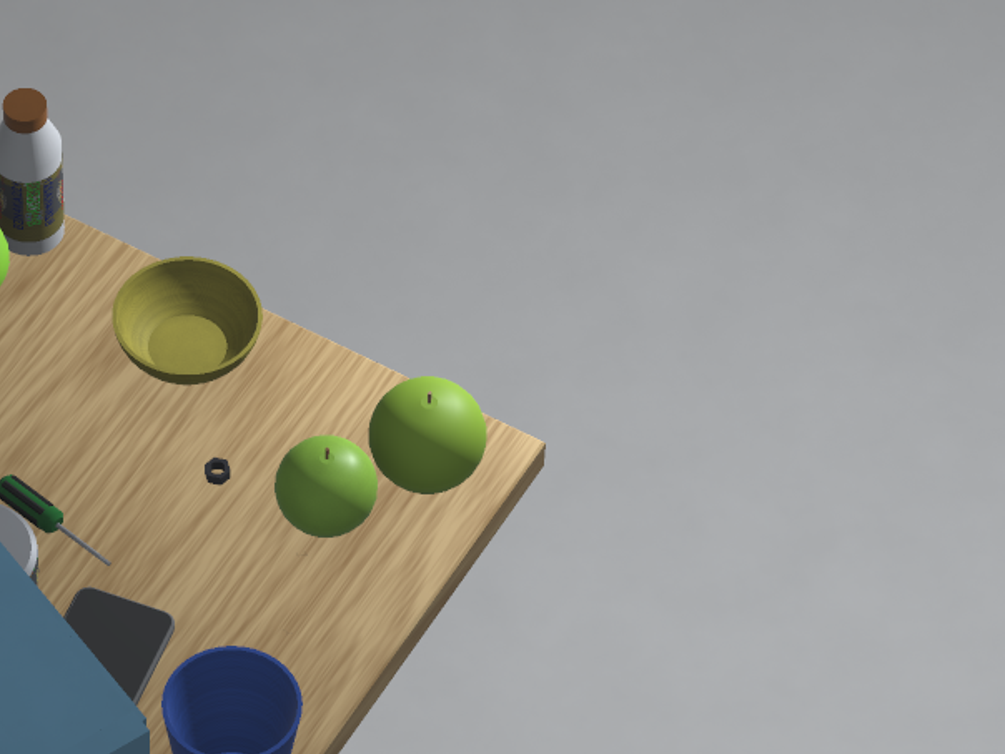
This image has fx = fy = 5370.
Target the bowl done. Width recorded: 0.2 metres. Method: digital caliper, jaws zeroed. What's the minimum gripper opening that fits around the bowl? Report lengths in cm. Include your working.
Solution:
True span ≈ 20.0 cm (given)
Answer: 20.0 cm
